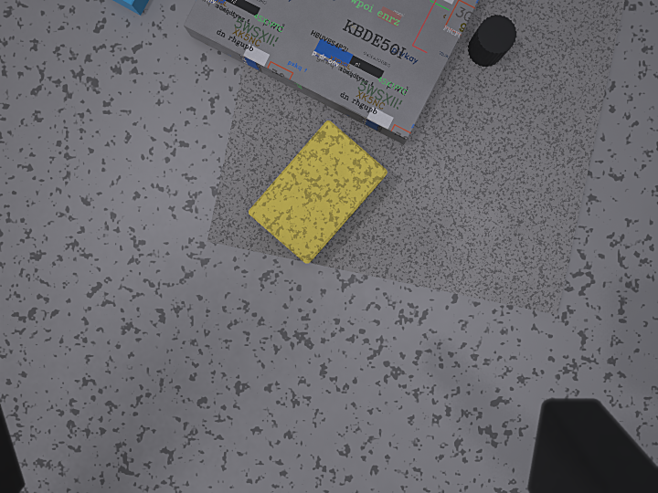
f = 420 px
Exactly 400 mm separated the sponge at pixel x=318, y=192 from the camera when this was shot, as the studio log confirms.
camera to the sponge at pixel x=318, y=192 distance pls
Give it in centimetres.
40
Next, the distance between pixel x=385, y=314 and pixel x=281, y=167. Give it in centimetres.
18.8
